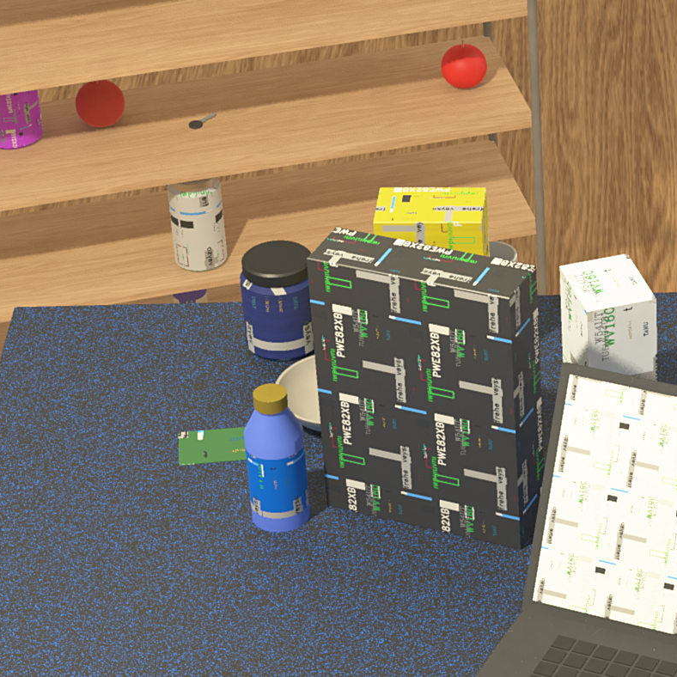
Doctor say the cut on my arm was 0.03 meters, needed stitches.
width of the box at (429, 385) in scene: 0.2 meters
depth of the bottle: 2.86 meters
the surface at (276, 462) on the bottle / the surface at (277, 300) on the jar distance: 0.28 meters
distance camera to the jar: 3.09 meters
